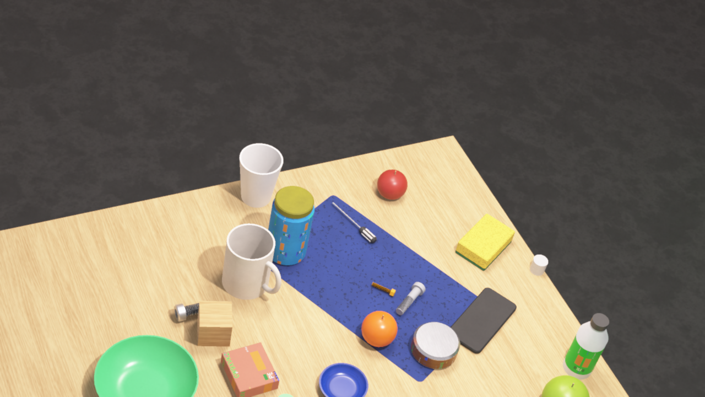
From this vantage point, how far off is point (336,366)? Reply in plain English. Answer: Close to 2.11 m.
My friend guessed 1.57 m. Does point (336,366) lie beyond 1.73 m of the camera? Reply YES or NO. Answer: YES
